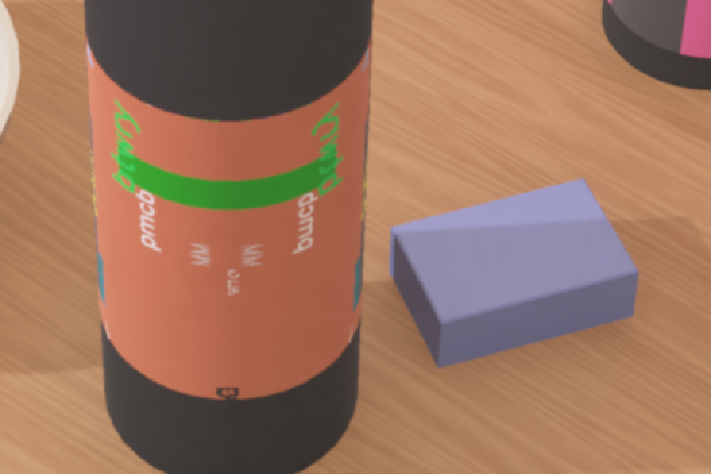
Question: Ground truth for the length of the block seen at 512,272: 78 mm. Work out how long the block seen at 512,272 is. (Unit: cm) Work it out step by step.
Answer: True size = 7.8 cm (given)
There's nothing to calculate: the length is 7.8 cm.
